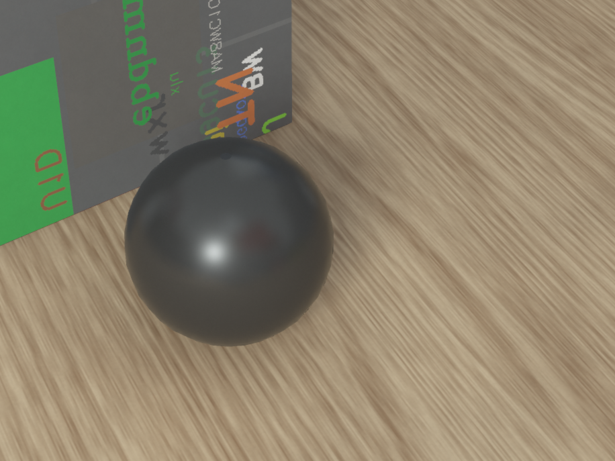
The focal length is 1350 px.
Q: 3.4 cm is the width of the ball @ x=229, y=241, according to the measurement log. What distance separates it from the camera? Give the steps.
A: Actual size ~ 3.4 cm (as stated)
Opposite edges: (155, 168), (302, 315)
Apparent size = sqrt((302 - 155)**2 + (315 - 168)**2) = 208 px
Depth = focal length * actual size / apparent size = 1350 * 3.4 / 208 = 22.1 cm
